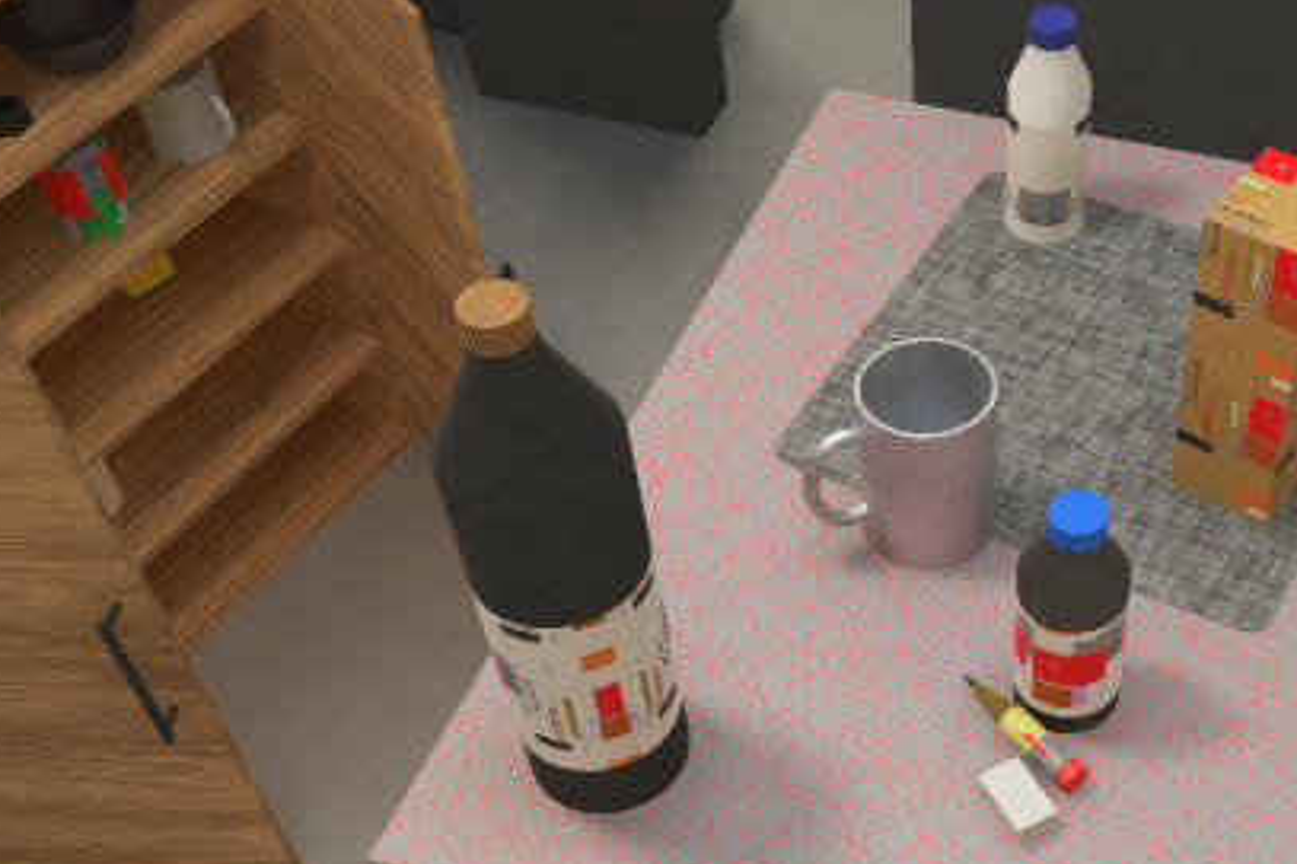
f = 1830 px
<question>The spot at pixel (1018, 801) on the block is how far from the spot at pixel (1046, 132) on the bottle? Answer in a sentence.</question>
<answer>As the crow flies, the spot at pixel (1046, 132) on the bottle to the spot at pixel (1018, 801) on the block is 467mm.</answer>
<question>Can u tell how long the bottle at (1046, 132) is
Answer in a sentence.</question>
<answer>The overall length of the bottle at (1046, 132) works out to 156mm.</answer>
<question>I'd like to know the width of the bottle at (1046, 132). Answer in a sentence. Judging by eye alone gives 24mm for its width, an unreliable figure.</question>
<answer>The bottle at (1046, 132) has a width of 51mm.</answer>
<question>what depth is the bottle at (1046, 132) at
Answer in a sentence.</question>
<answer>The bottle at (1046, 132) sits 1165mm from the camera.</answer>
